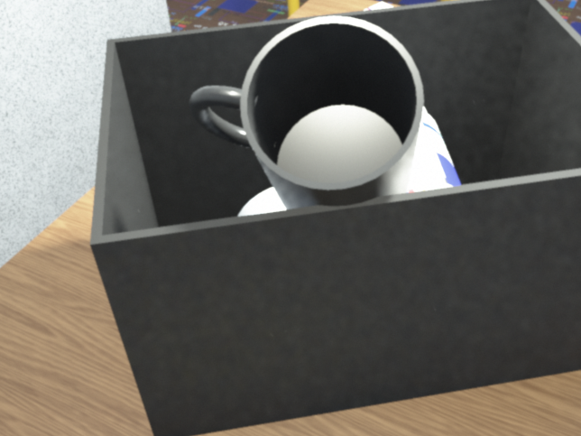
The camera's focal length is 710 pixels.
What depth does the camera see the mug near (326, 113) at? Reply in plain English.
It's about 424 mm away.

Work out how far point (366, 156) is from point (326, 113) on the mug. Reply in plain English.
Estimated: 36 mm.

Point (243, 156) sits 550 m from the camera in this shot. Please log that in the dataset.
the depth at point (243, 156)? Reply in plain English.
About 548 mm, going by the photo. Is 550 m a typo?

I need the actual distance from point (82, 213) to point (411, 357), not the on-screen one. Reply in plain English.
My estimate is 320 mm.

